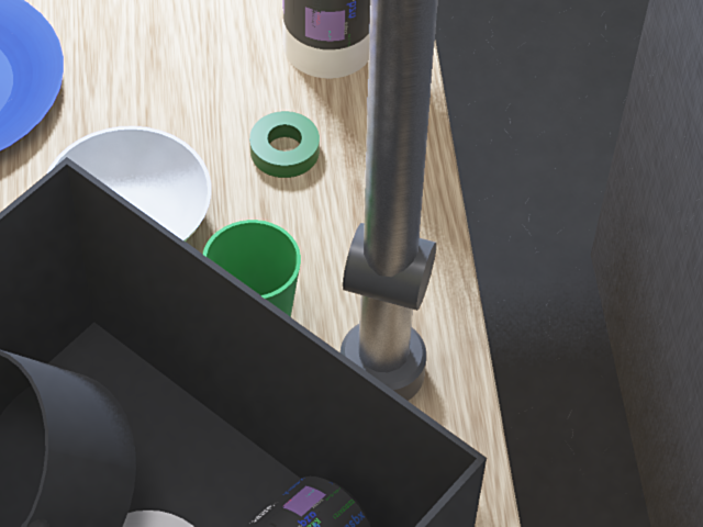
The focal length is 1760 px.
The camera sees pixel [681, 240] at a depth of 210 centimetres.
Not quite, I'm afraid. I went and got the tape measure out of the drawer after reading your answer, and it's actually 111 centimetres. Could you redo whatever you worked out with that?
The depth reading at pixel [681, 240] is 111 centimetres.
